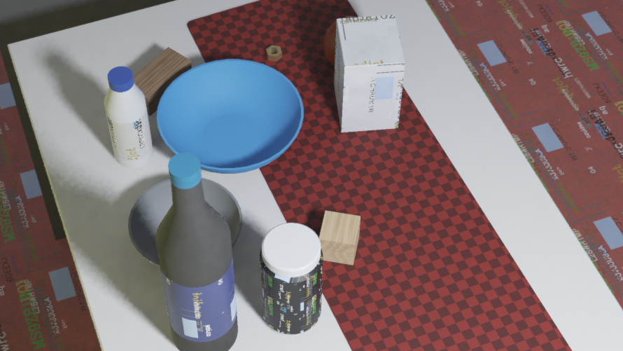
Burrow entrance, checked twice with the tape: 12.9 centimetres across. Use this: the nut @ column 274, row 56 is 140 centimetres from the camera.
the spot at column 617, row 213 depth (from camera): 208.3 centimetres.
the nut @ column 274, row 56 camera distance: 140 centimetres.
